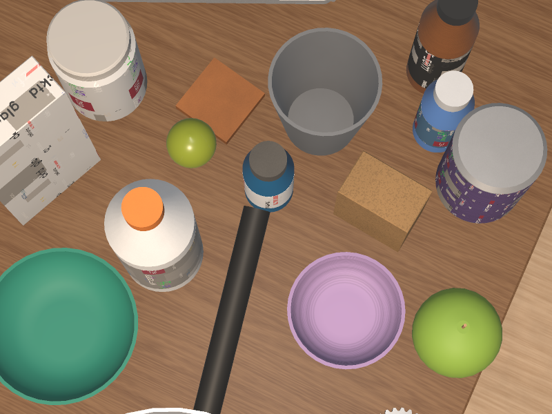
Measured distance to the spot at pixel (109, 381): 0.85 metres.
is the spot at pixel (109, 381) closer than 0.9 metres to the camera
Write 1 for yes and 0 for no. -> 1
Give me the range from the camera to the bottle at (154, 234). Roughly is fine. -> about 0.78 metres
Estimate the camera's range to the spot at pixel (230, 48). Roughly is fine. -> about 0.94 metres
